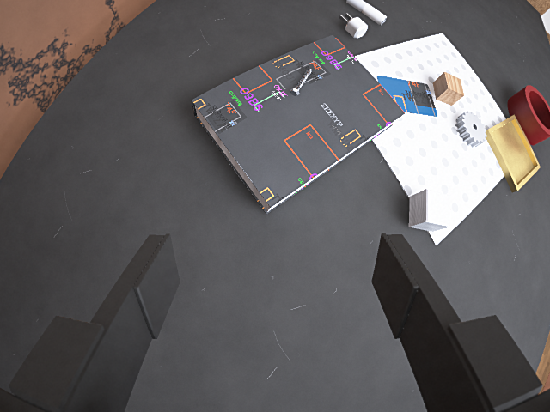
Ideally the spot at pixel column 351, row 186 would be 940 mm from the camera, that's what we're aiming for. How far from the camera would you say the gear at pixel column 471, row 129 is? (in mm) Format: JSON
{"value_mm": 326}
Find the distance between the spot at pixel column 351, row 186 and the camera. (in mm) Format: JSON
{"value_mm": 297}
